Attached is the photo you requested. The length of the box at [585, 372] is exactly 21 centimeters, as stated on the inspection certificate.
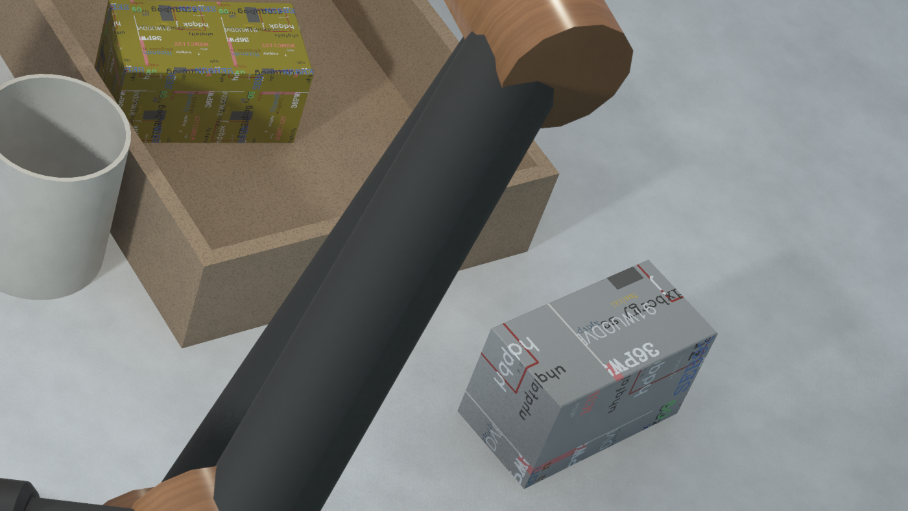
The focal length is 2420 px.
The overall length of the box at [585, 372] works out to 21 centimeters.
